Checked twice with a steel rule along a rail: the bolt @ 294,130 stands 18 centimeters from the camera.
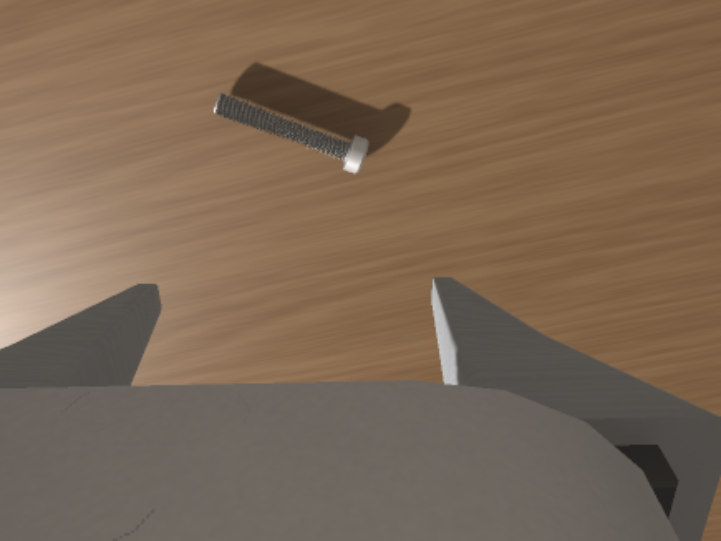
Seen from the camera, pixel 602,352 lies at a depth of 22.5 centimeters.
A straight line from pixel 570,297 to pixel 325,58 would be 11.7 centimeters long.
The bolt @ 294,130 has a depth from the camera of 18 centimeters.
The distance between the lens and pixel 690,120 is 18.4 centimeters.
